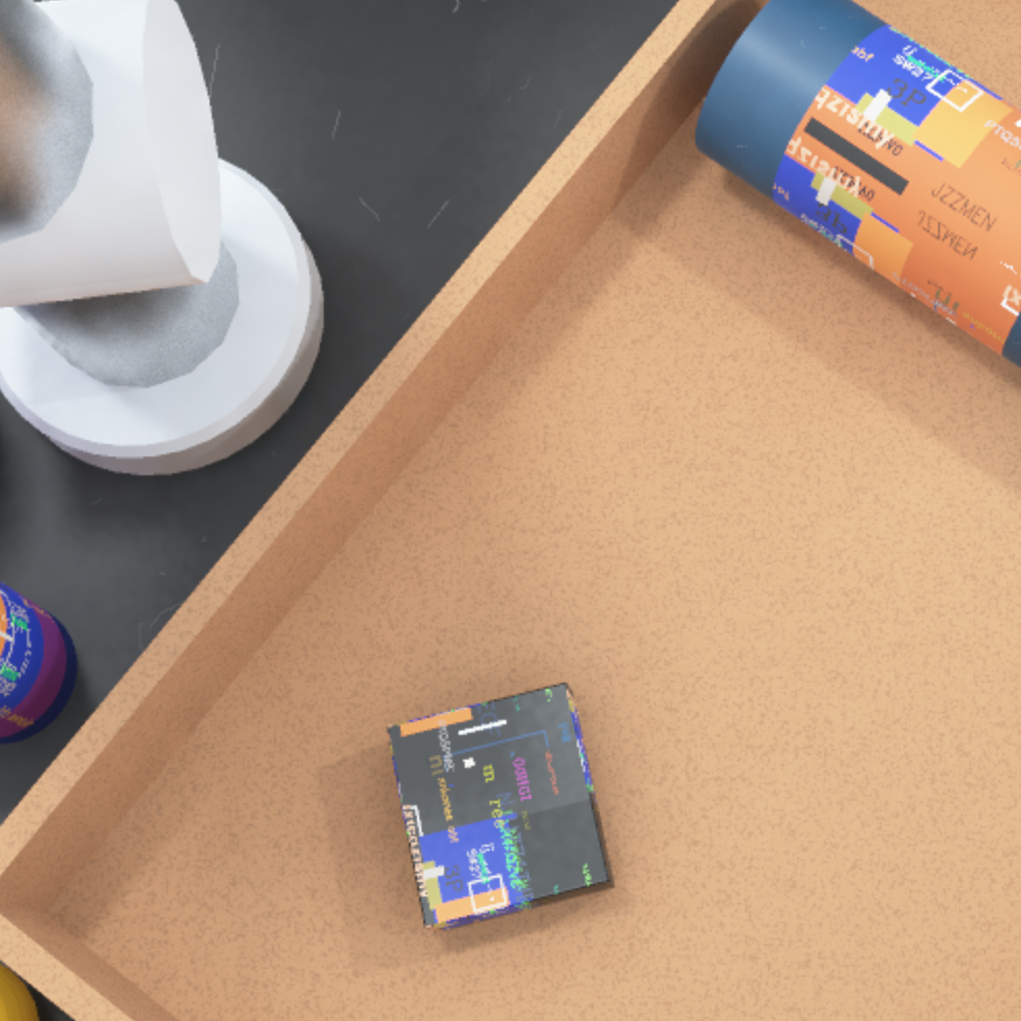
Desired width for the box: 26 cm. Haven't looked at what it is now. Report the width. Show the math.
Distance ≈ 87.5 cm
Edge pixels: (407, 828), (592, 788)
Span in the image = √((592 - 407)² + (828 - 788)²) = 189 px
Focal length ≈ 2260 px
Real span = distance × span in the image / focal length = 87.5 × 189 / 2260 = 7.3 cm
